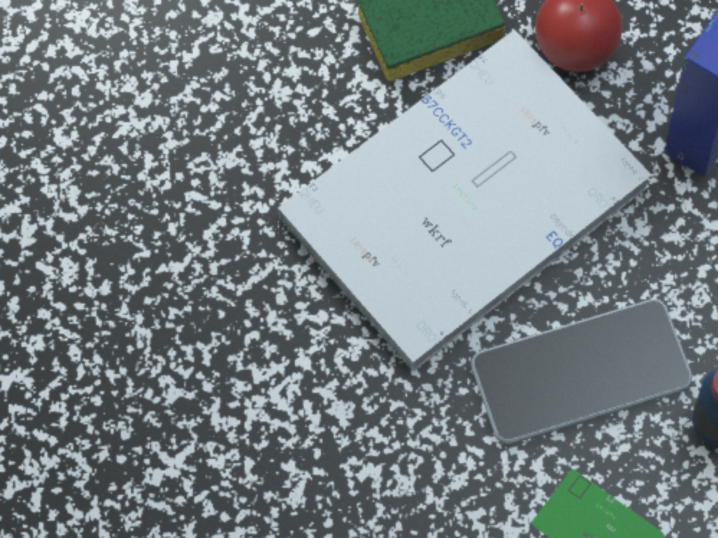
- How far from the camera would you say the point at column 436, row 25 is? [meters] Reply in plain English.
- It's about 2 m away.
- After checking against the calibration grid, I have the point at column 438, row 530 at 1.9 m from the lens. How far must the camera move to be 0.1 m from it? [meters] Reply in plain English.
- That would be 1.8 m.
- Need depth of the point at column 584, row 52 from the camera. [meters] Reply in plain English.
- The depth is 2 m.
